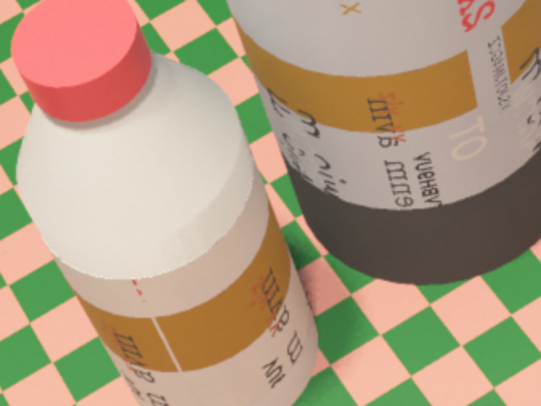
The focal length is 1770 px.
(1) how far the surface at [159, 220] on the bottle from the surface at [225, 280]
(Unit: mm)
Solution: Measured in 3D, the distance from the surface at [159, 220] on the bottle to the surface at [225, 280] is 34 mm.
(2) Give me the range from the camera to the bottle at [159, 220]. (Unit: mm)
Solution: The bottle at [159, 220] sits 427 mm from the camera.
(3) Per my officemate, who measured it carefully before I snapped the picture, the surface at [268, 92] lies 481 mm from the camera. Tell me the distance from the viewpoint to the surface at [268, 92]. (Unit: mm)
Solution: The depth of the surface at [268, 92] is 481 mm.
